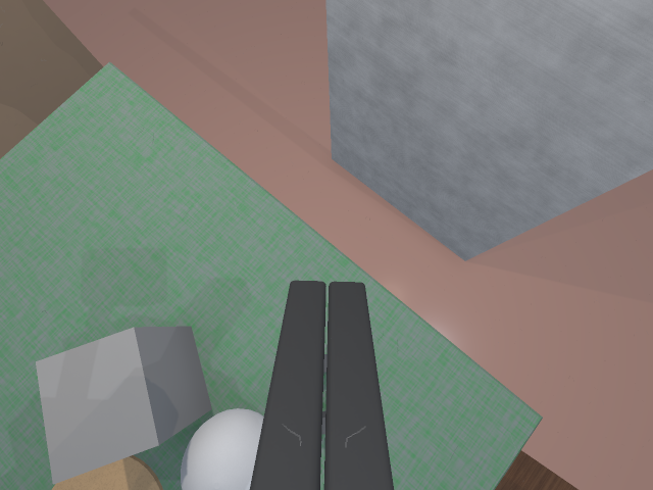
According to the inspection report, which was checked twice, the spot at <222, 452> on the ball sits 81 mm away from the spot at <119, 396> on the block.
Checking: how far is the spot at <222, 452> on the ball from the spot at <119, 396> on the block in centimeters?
8.1 cm
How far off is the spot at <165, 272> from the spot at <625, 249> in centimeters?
About 150.2 cm
